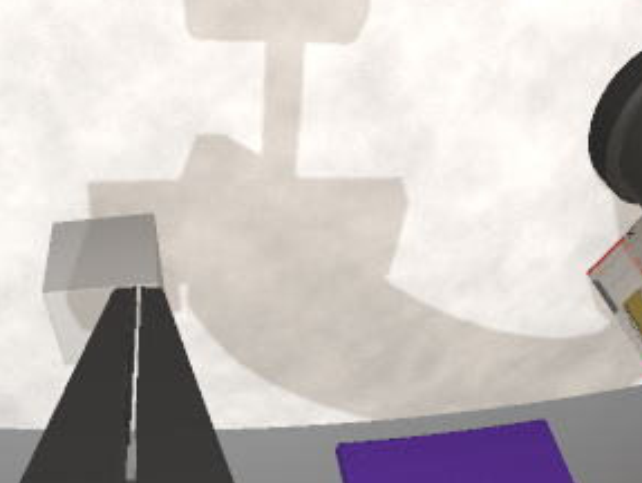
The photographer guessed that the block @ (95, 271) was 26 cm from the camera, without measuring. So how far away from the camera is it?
Approximately 24.8 cm
